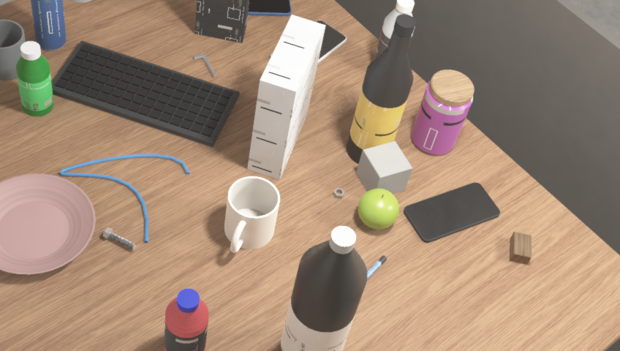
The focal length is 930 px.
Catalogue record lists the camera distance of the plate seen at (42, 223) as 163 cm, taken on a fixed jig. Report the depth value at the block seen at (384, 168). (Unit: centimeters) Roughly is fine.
Roughly 173 cm
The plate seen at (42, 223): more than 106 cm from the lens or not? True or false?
True
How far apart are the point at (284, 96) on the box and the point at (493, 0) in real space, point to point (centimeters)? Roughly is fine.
Roughly 68 cm
